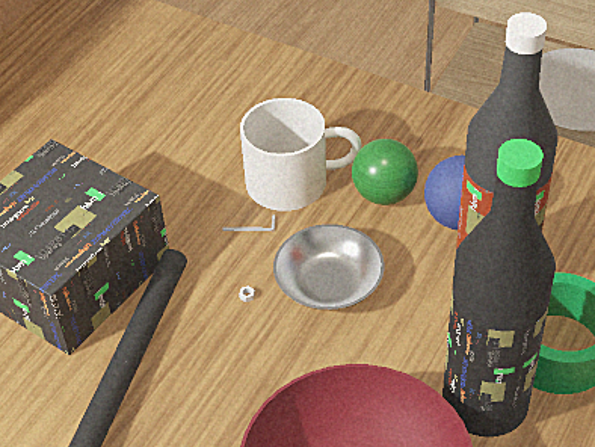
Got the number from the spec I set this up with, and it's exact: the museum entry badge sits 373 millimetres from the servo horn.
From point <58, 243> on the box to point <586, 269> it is 496 millimetres.
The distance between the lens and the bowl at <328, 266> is 1116 millimetres.
